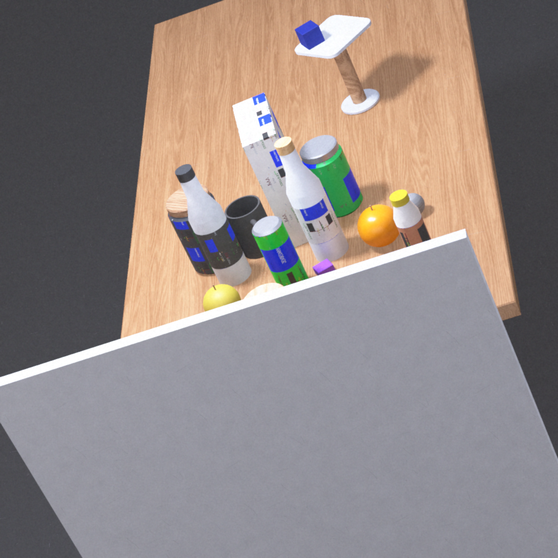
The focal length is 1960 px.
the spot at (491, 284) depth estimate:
10.1 ft
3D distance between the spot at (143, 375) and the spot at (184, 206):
2.3 ft
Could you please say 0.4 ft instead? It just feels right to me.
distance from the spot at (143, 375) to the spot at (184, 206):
2.3 ft
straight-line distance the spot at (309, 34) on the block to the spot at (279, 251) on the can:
1.8 ft
